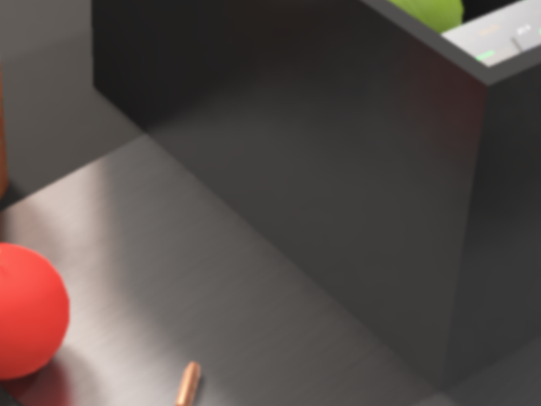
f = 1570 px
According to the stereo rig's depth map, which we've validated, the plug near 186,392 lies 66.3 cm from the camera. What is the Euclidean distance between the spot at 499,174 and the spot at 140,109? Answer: 25 cm
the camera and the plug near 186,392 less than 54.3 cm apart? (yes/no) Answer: no
